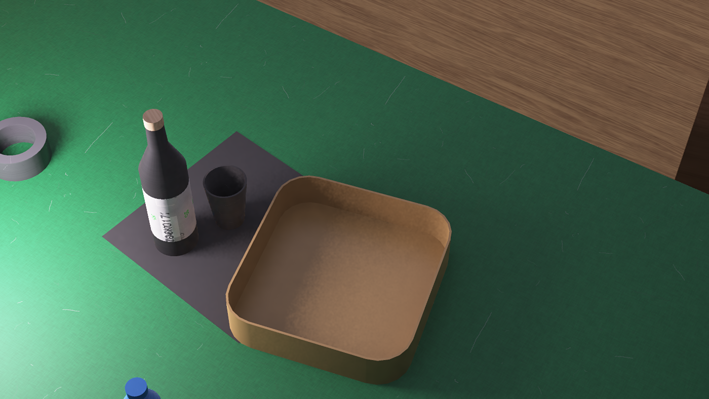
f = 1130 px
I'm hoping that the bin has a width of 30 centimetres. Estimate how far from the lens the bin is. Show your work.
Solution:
Real size ≈ 31.6 cm
Edges: (247, 248), (432, 305)
Apparent size = sqrt((432 - 247)^2 + (305 - 248)^2) = 194 px
Depth = focal length * real size / apparent size = 1130 * 31.6 / 194 = 184.1 cm
